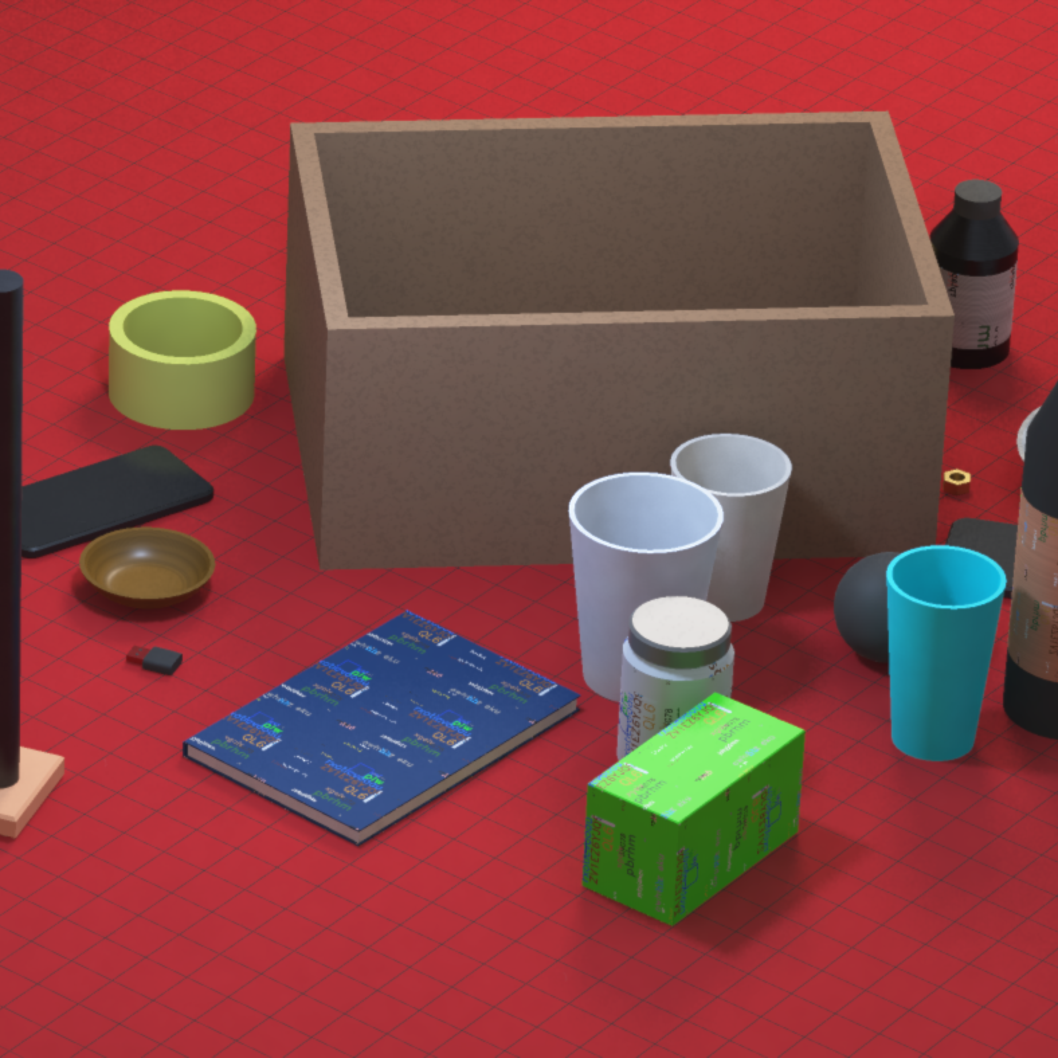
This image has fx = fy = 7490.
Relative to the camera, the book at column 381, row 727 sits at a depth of 442 centimeters.
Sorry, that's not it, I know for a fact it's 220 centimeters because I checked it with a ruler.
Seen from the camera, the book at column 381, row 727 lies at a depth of 220 centimeters.
